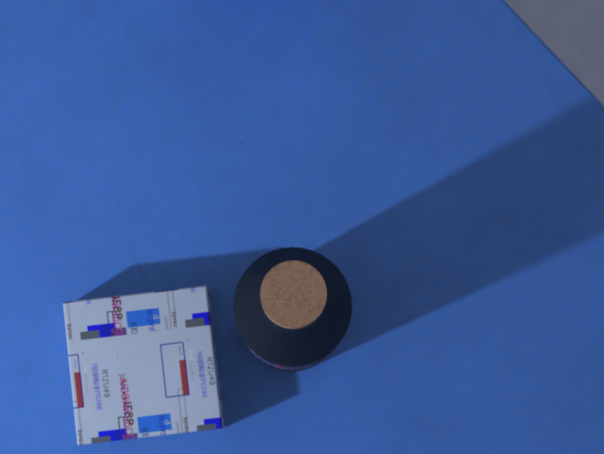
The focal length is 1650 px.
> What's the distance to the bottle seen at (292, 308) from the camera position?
It's 0.741m away.
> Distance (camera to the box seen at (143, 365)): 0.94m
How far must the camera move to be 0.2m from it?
That comes to 0.74m.
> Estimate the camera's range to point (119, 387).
0.939m.
